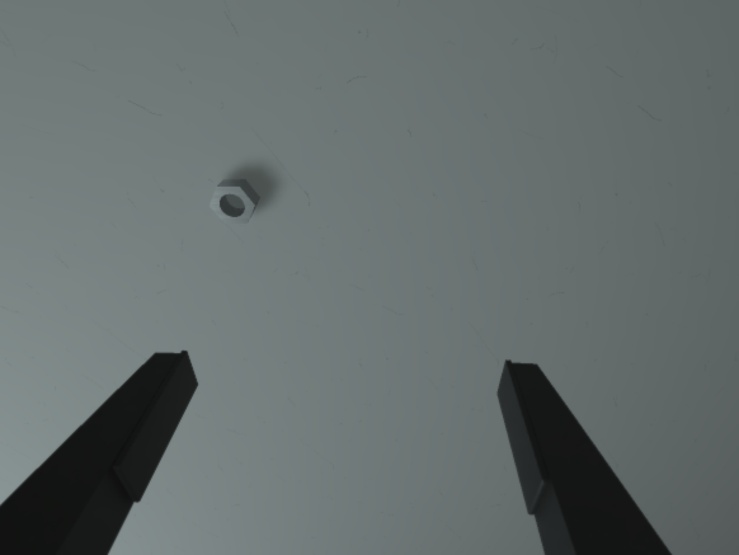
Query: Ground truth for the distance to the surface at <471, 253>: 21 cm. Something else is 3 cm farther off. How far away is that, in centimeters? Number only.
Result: 24
